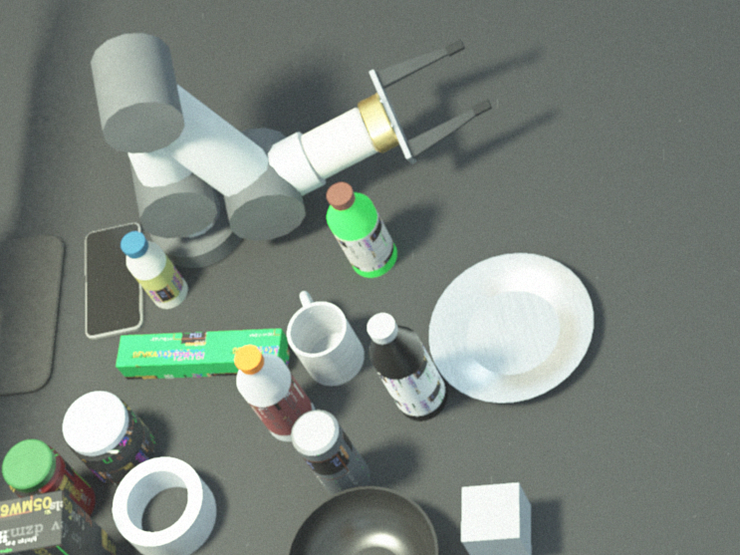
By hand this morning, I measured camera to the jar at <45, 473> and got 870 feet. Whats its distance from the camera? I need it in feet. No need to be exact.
870 feet can't be right. It looks like about 7 feet.
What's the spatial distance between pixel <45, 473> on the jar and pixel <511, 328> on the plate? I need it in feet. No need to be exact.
2 feet
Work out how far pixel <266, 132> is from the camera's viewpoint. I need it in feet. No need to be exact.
8 feet
